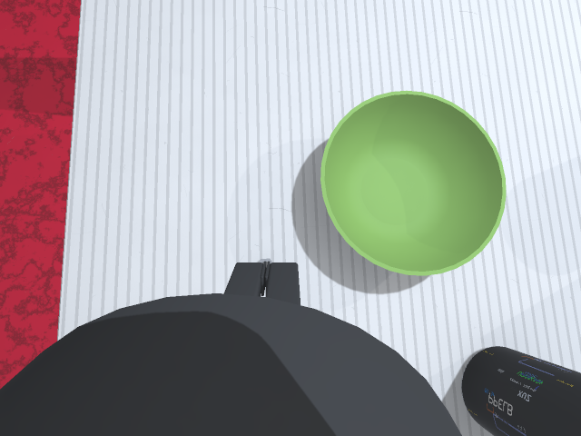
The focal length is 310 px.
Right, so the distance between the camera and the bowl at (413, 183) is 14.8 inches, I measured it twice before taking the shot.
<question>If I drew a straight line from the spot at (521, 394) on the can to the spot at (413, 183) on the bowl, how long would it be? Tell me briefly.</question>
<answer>Straight line: 8.9 inches.</answer>
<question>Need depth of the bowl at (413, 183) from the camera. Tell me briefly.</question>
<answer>Using the given value, 14.8 inches.</answer>
